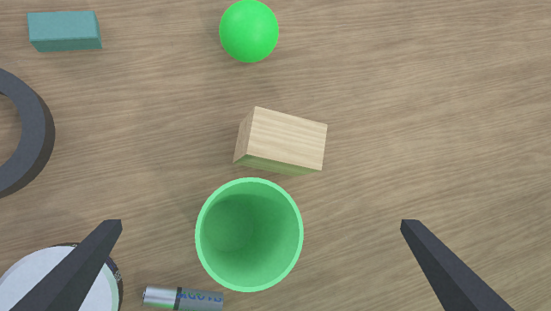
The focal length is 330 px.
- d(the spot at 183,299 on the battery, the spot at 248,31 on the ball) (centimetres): 23.4
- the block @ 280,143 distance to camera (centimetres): 27.2
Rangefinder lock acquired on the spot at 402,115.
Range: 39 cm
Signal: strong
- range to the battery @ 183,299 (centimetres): 27.4
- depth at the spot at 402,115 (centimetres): 39
